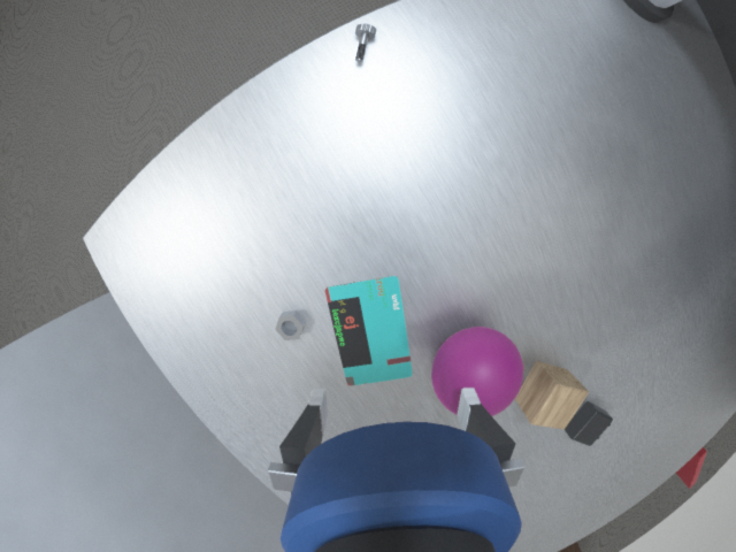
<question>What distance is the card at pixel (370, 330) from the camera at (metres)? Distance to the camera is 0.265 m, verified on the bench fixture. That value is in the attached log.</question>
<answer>No need to estimate: it's 0.265 m.</answer>
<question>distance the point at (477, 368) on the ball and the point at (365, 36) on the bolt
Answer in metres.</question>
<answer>0.255 m</answer>
